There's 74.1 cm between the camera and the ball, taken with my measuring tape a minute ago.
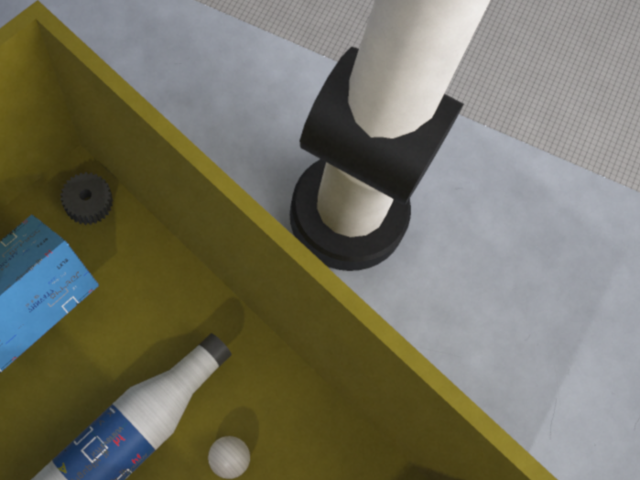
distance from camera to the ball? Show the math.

Depth = 74.1 cm (as stated)
There's nothing to calculate: the depth is 74.1 cm.
